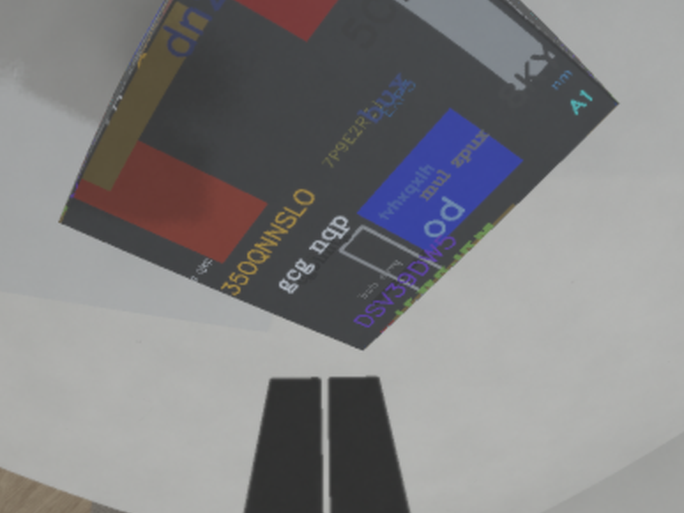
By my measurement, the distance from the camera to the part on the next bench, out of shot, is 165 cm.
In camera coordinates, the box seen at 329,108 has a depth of 14.9 cm.
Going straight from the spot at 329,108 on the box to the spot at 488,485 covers 44 cm.
